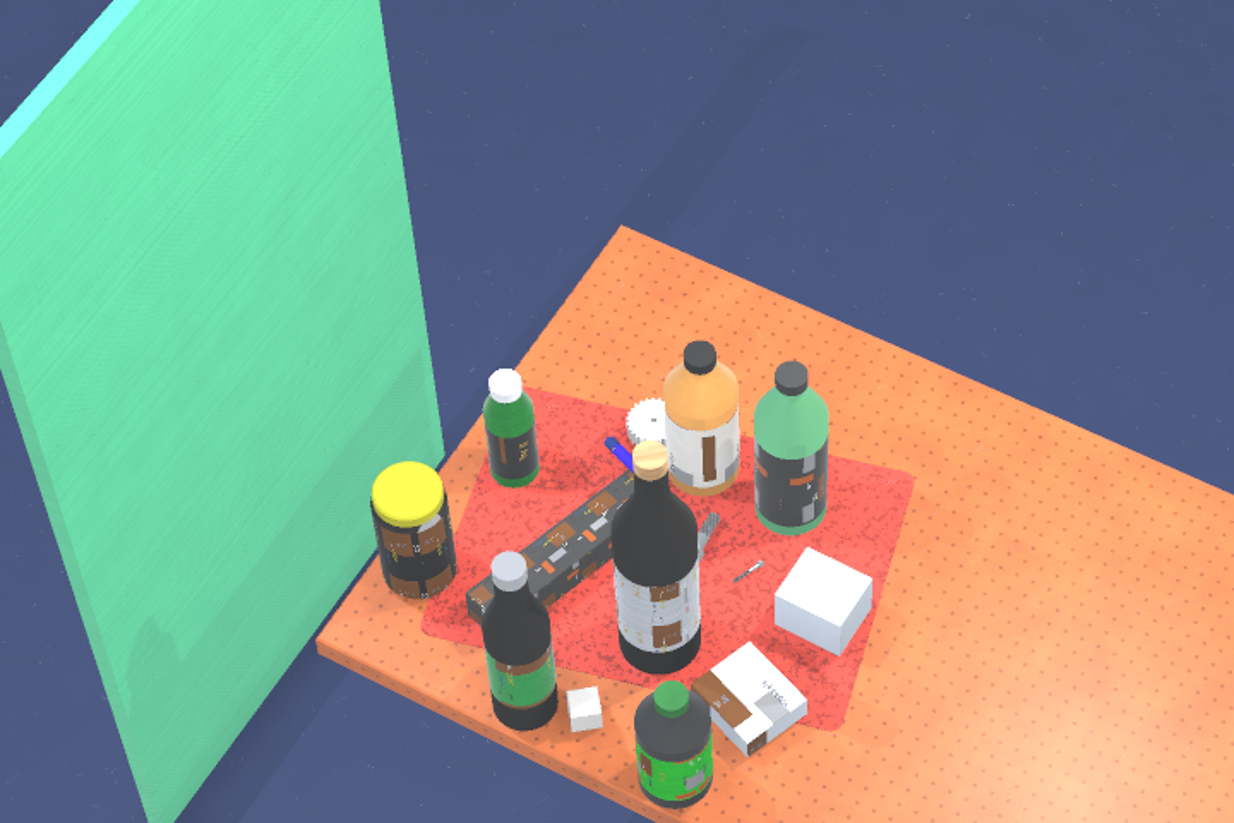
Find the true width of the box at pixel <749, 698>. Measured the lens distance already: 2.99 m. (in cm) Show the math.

Depth: about 299.0 cm, as given
Endpoints: (716, 722), (781, 674)
Apparent size = sqrt((781 - 716)^2 + (722 - 674)^2) = 81 px
Focal length: about 3320 px
Real size = depth * apparent size / focal length = 299.0 * 81 / 3320 = 7.3 cm
